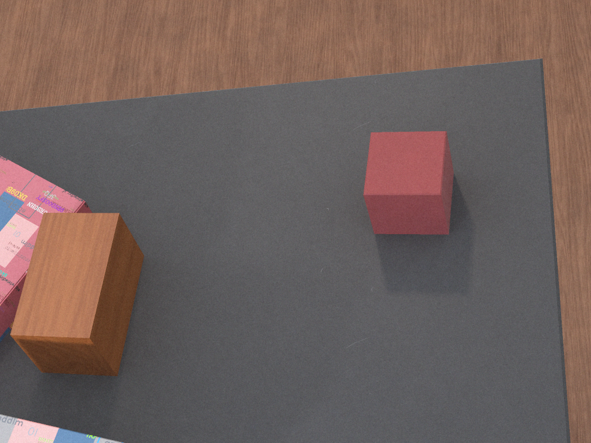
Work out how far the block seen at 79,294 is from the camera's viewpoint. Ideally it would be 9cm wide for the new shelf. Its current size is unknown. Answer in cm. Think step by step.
Real size ~ 8.1 cm
Endpoints: (25, 280), (133, 304)
Size in pixels = sqrt((133 - 25)**2 + (304 - 280)**2) = 111 px
Focal length ~ 1250 px
Distance from the camera = focal length * real size / size in pixels = 1250 * 8.1 / 111 = 91.2 cm
